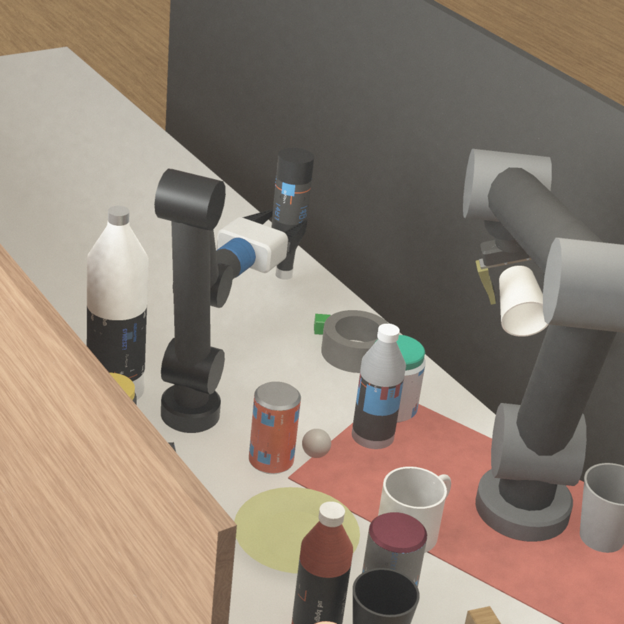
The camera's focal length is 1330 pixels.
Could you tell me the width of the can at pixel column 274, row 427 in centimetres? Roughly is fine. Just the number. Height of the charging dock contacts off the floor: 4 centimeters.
6
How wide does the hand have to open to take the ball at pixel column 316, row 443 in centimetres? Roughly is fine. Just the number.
4
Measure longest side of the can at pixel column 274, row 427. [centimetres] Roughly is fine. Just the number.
13
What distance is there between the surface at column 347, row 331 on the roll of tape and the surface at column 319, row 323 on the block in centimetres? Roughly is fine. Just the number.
5
